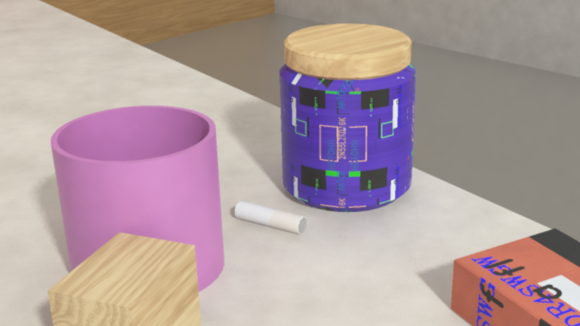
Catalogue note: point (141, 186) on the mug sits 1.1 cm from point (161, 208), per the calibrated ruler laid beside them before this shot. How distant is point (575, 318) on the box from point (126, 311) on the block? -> Roughly 13.3 cm
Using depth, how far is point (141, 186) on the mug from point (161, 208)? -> 1.1 cm
